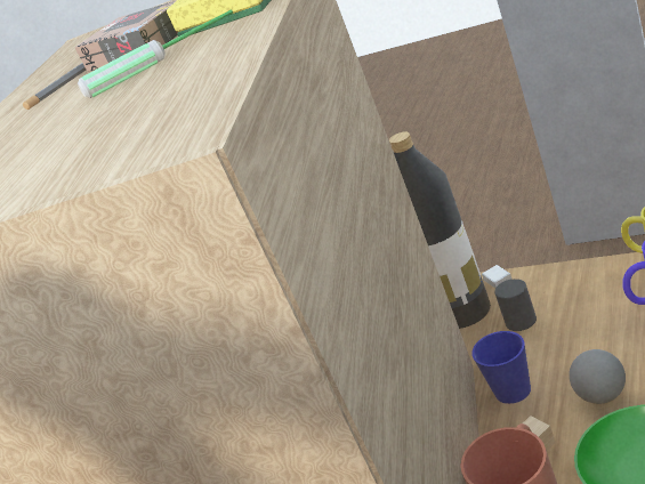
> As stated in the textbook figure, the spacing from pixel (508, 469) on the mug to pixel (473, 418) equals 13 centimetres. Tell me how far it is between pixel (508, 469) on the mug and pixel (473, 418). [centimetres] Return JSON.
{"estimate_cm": 13}
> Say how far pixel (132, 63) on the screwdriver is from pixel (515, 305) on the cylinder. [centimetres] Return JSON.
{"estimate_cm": 69}
